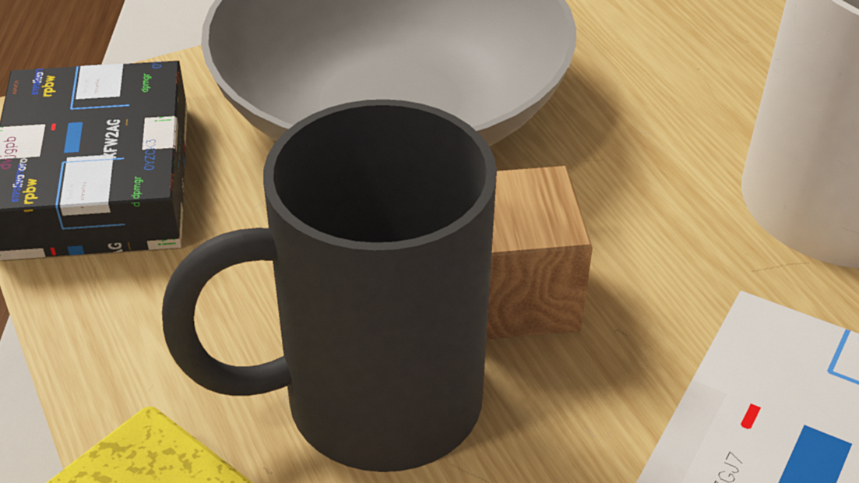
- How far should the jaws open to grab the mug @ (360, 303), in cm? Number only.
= 9.5
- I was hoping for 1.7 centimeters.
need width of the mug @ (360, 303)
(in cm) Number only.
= 9.5
